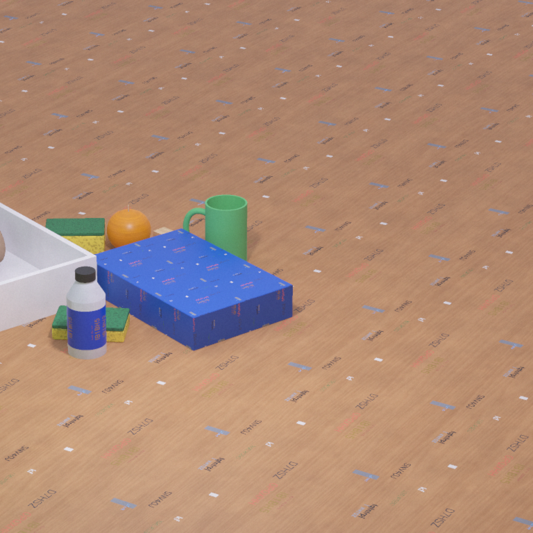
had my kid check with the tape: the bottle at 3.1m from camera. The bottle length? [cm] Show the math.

Distance: about 310.0 cm (from the question)
Opposite edges: (85, 266), (87, 358)
Apparent size = sqrt((87 - 85)^2 + (358 - 266)^2) = 92 px
Focal length: about 2090 px
Actual size = distance * apparent size / focal length = 310.0 * 92 / 2090 = 13.6 cm
